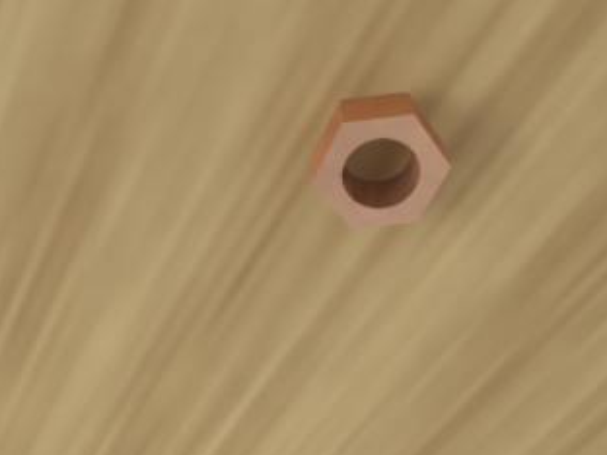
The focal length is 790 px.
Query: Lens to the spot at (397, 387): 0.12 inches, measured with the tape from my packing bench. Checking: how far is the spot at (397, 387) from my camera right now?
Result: 0.12 inches can't be right. It looks like about 7 inches.
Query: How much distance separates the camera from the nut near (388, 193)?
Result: Approx. 5 inches.
